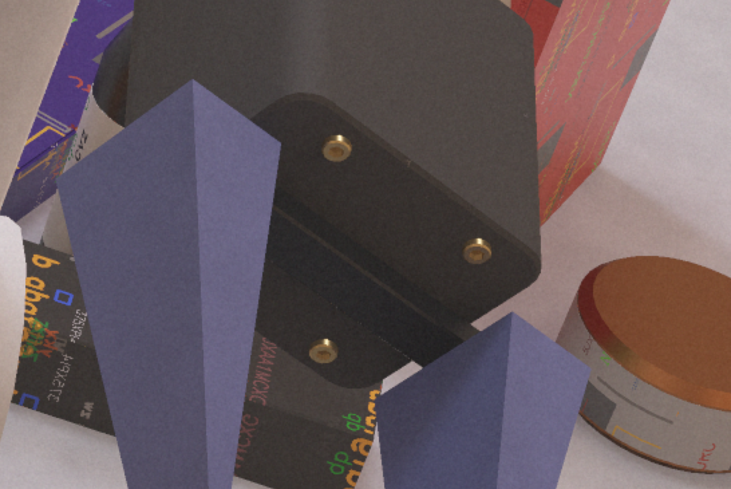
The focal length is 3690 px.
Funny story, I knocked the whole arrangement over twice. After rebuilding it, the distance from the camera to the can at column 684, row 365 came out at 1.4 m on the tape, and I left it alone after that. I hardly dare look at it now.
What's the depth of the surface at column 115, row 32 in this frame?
1.485 m
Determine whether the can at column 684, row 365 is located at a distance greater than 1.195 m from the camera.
yes
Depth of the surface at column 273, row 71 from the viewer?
0.684 m
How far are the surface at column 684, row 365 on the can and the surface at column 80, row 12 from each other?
0.288 m
